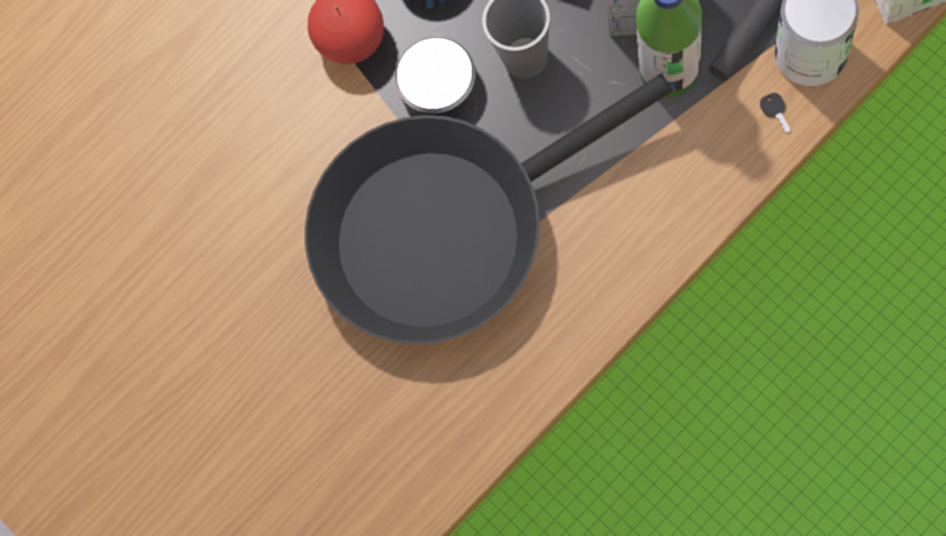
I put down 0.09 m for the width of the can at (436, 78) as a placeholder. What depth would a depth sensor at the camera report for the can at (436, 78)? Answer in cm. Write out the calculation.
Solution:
Actual size ≈ 8.6 cm
Edge pixels: (395, 77), (478, 77)
Apparent size = 478 - 395 = 83 px
Focal length ≈ 1510 px
Distance from the camera = focal length × actual size / apparent size = 1510 × 8.6 / 83 = 156.5 cm
